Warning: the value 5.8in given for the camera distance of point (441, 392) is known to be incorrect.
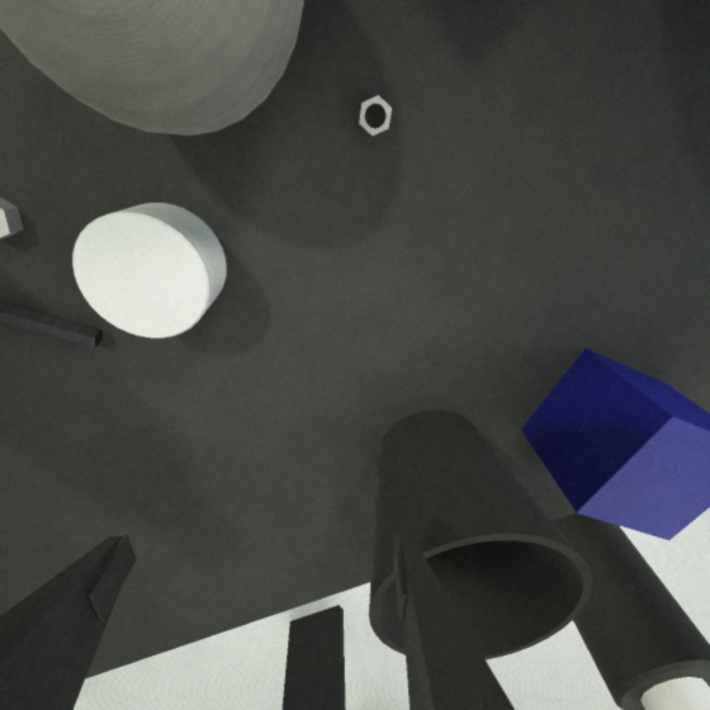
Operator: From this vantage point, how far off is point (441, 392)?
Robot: 7.1in.
